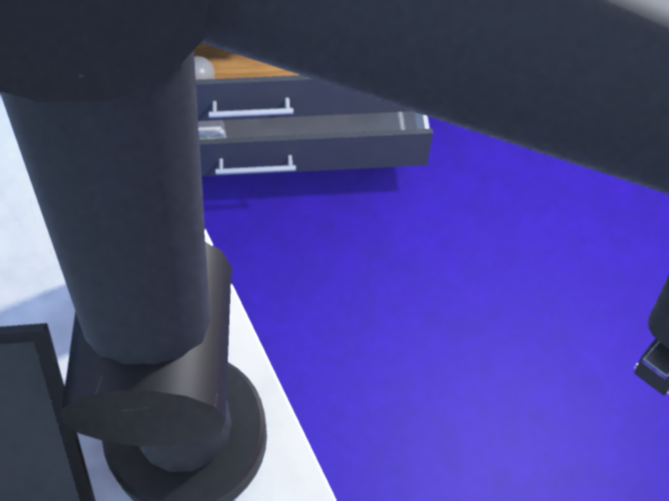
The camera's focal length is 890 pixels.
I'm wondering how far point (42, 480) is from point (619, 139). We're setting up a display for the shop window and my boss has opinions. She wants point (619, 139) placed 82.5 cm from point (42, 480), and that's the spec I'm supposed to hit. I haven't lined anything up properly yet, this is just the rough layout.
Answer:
roughly 49.7 cm
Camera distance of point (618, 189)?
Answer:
Its depth is about 203.5 cm.
